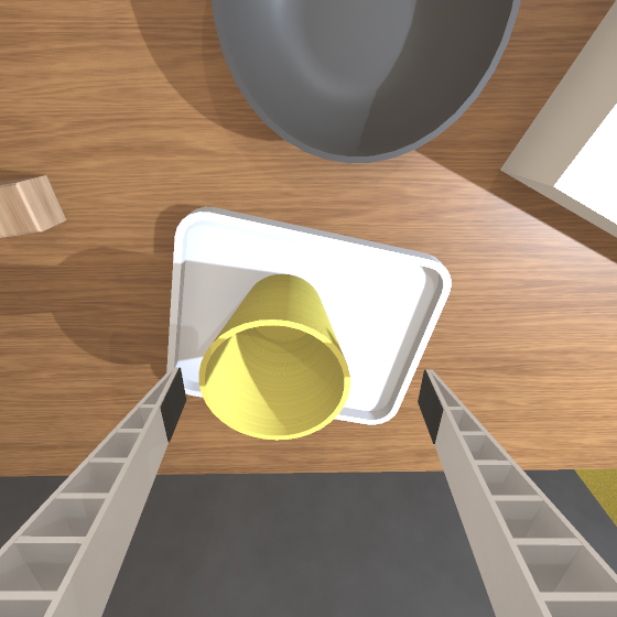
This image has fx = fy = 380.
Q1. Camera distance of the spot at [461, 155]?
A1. around 0.214 meters

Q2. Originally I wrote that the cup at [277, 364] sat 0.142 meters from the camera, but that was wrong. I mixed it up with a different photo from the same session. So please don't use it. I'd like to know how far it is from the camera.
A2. around 0.245 meters

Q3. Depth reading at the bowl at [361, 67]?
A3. around 0.191 meters

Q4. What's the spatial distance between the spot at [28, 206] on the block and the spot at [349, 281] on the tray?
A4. around 0.186 meters

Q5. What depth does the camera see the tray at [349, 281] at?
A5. around 0.247 meters

